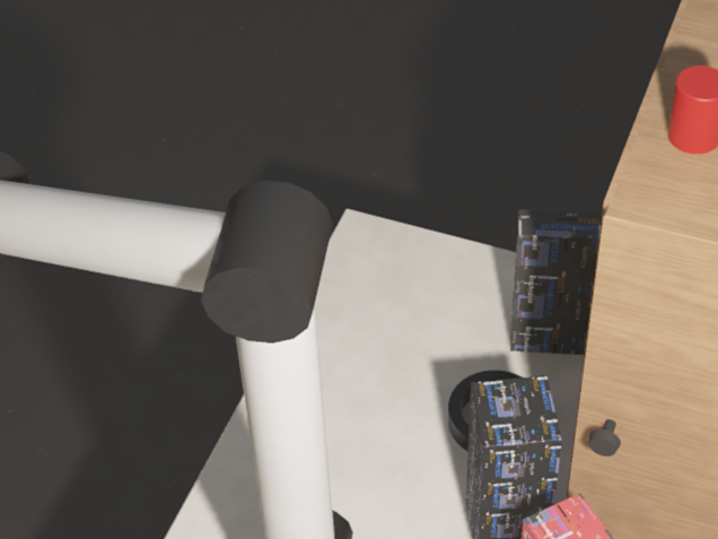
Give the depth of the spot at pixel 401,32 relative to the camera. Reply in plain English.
Relative to the camera, the spot at pixel 401,32 sits at a depth of 3284 mm.
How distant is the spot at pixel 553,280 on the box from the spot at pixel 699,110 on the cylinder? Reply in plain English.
The vector from the spot at pixel 699,110 on the cylinder to the spot at pixel 553,280 on the box has a length of 469 mm.
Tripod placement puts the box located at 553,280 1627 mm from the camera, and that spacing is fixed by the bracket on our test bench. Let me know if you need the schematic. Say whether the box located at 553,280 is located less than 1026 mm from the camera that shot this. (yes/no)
No
